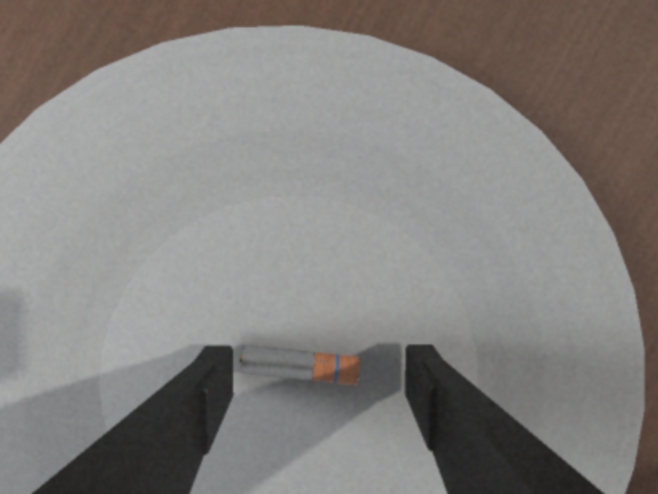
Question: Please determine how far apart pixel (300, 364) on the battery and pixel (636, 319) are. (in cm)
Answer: approx. 12.4 cm

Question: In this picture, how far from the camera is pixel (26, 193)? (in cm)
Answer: approx. 13.2 cm

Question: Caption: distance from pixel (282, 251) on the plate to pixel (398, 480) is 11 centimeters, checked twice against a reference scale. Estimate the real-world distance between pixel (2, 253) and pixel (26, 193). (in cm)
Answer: approx. 2.4 cm

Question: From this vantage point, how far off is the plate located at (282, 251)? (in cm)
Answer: approx. 15.7 cm

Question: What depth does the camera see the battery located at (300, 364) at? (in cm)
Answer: approx. 15.2 cm

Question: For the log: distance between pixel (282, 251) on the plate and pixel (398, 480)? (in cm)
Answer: 11 cm

